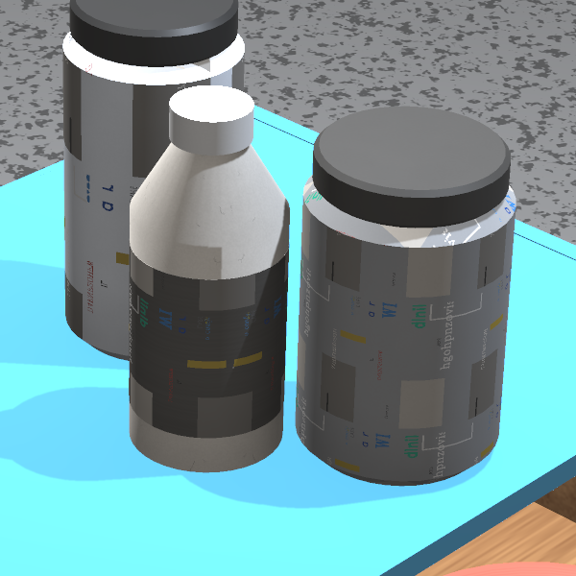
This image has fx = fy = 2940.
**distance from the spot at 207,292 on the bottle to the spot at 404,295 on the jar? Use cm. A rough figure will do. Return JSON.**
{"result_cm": 7}

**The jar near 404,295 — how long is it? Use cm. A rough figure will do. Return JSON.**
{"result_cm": 14}

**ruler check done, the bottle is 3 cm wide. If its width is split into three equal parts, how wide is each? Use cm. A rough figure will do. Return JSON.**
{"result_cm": 1}

